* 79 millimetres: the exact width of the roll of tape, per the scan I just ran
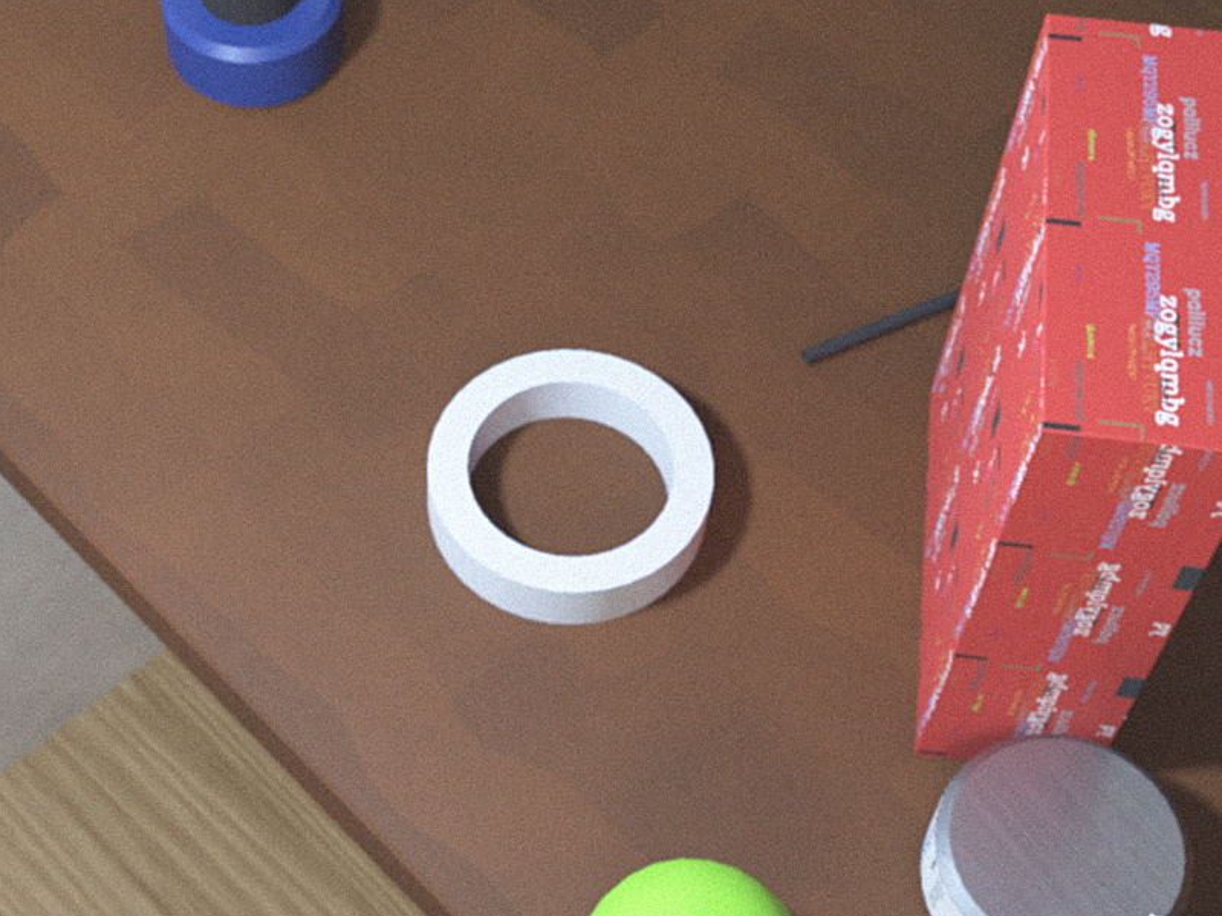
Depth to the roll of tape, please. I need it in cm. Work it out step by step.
Actual size = 7.9 cm (as stated)
Edges: (429, 487), (711, 487)
Size in pixels = 711 - 429 = 282 px
Focal length ≈ 2470 px
Depth = focal length × actual size / size in pixels = 2470 × 7.9 / 282 = 69.2 cm
